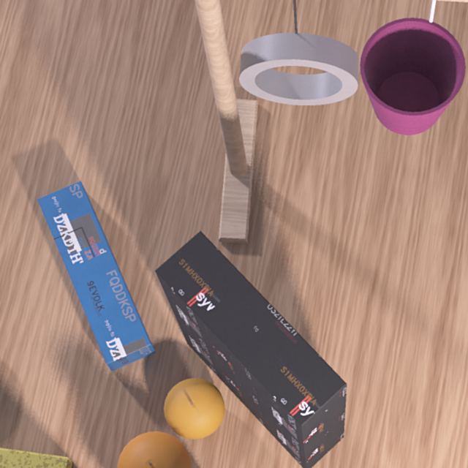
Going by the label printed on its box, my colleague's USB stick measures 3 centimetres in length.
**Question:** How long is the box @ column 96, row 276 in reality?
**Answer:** 20 centimetres

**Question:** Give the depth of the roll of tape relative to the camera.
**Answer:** 121 centimetres

